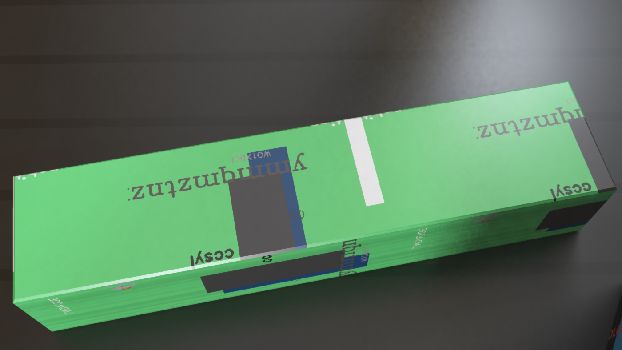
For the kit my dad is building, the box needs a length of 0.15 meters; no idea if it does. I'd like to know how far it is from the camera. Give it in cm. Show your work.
Physical size ≈ 19.5 cm
Edges: (12, 257), (601, 155)
Apparent size = sqrt((601 - 12)^2 + (257 - 155)^2) = 598 px
Focal length ≈ 680 px
Distance = focal length * physical size / apparent size = 680 * 19.5 / 598 = 22.2 cm
